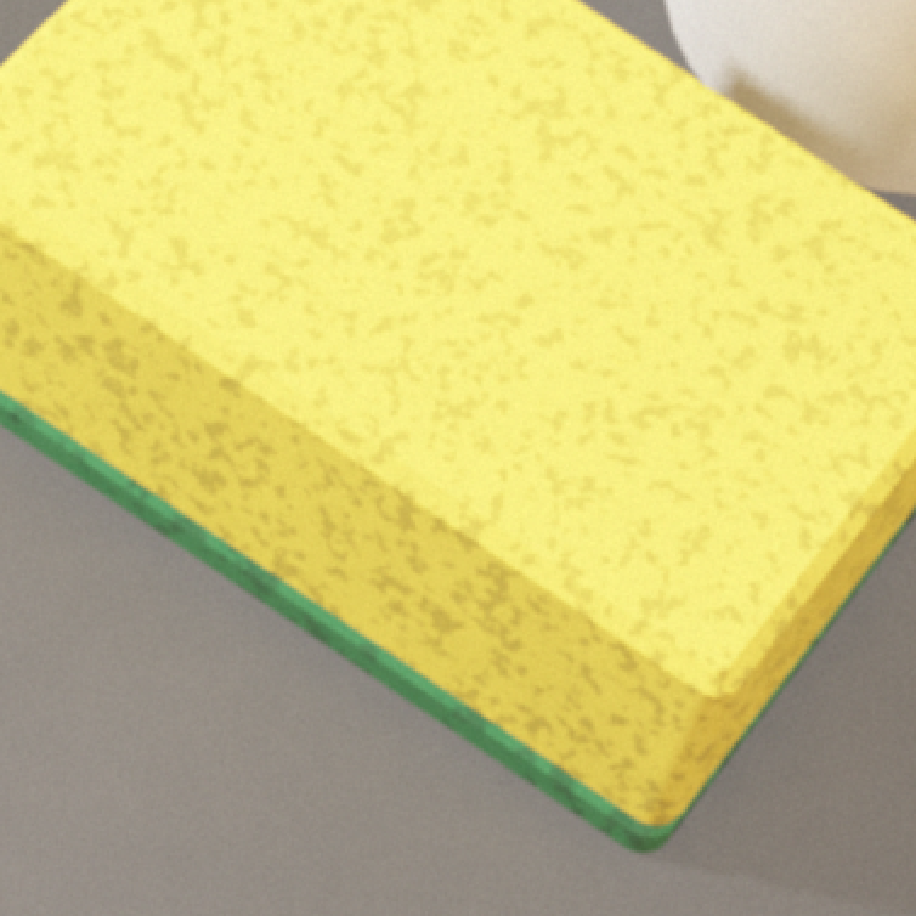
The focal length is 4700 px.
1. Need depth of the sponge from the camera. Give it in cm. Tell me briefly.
Looks like 53.2 cm.
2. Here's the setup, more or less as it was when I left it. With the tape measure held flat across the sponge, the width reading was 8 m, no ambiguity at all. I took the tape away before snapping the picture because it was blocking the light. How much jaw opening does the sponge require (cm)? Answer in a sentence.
I think there's been a mix-up: it looks like 8 cm, not 8 m.
